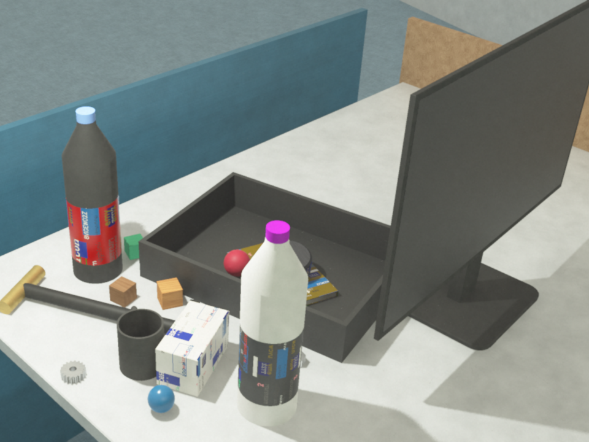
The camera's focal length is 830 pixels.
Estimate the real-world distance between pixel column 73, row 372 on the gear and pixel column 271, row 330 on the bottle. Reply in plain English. The vector from pixel column 73, row 372 on the gear to pixel column 271, row 330 on the bottle has a length of 34.2 cm.
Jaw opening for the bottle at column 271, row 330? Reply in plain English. The physical width of the bottle at column 271, row 330 comes out to 8.5 cm.
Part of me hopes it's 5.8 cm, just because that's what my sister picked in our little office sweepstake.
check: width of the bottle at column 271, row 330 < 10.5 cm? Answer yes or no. yes
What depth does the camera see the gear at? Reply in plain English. Measured from the camera, the gear is 124.5 cm away.
